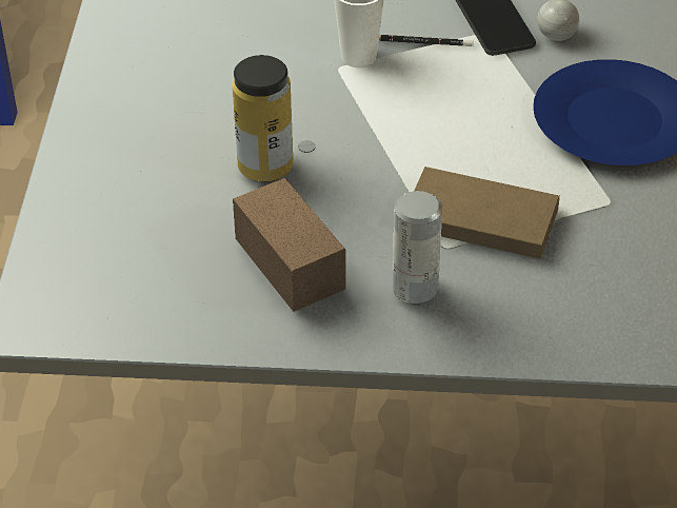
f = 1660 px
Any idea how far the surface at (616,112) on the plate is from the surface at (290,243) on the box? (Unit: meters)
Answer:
0.51 meters
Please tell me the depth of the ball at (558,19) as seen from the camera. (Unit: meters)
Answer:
2.21 meters
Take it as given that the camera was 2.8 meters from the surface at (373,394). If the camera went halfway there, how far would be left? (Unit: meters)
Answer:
1.4 meters
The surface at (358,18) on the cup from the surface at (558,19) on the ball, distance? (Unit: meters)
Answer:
0.27 meters
